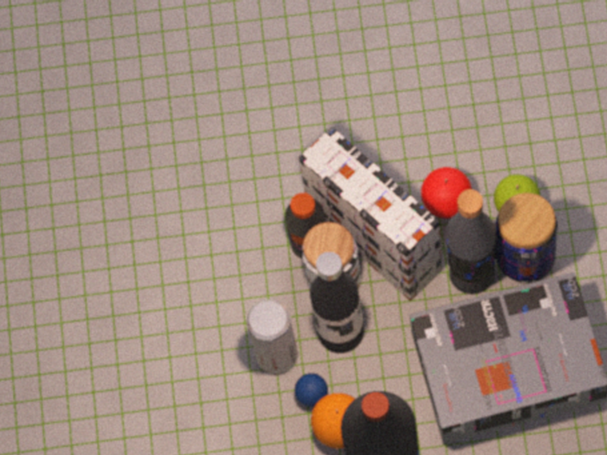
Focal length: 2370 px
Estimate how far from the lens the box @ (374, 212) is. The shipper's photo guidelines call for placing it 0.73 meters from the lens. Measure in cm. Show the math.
True size ≈ 23.6 cm
Opposite edges: (304, 153), (438, 273)
Apparent size = √((438 - 304)² + (273 - 153)²) = 180 px
Depth = focal length · true size / apparent size = 2370 · 23.6 / 180 = 310.7 cm
